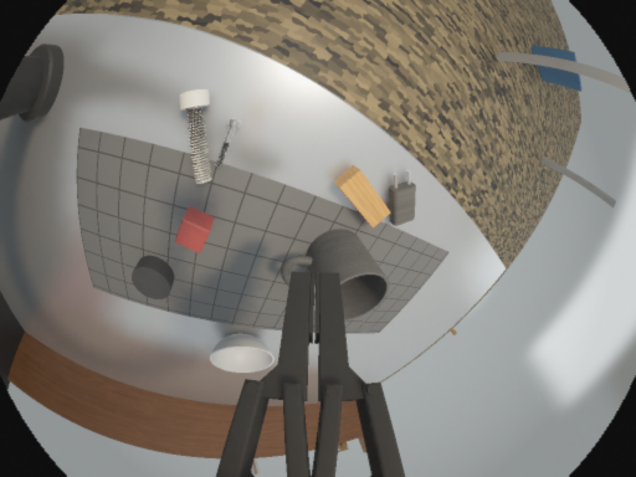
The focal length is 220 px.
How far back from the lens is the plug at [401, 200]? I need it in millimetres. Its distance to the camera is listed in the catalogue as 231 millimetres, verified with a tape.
231

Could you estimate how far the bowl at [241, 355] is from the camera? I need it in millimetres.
338

